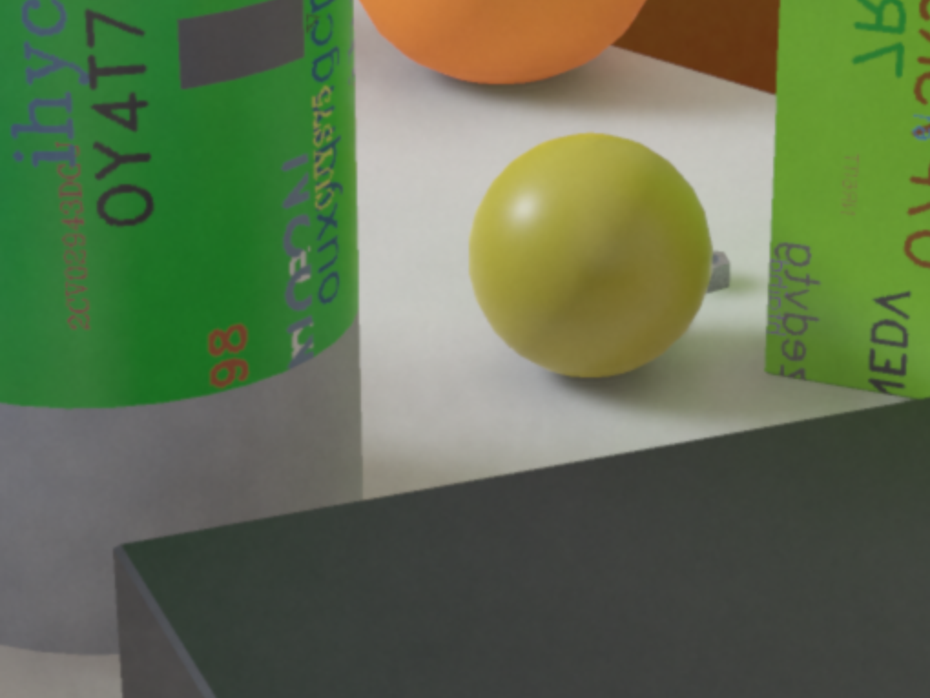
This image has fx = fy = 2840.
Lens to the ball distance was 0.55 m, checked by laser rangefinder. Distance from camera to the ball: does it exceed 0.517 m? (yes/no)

Yes

